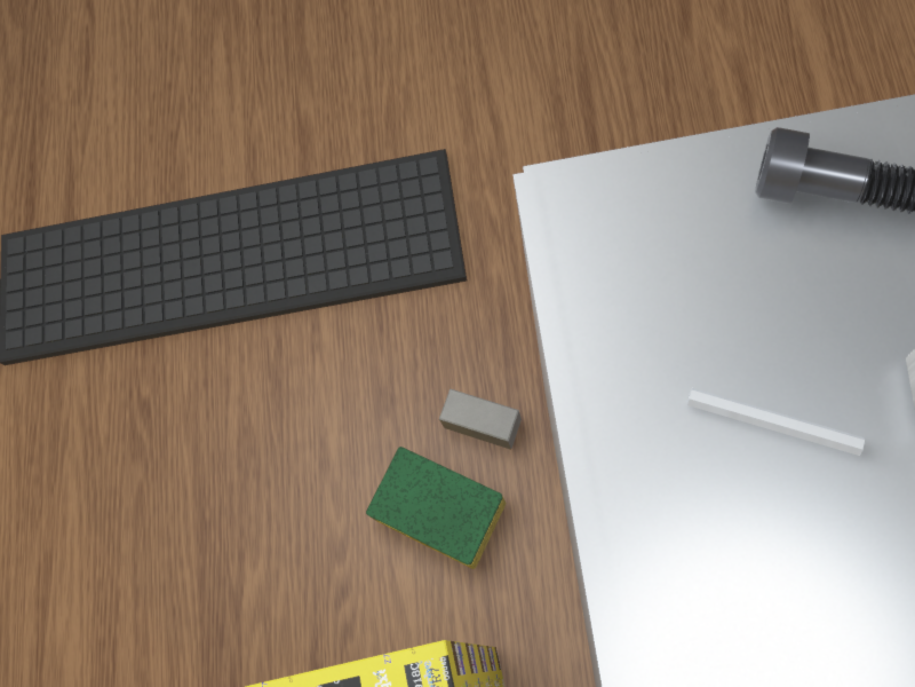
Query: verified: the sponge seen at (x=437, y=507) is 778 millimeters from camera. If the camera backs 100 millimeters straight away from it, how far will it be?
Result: 878 millimeters
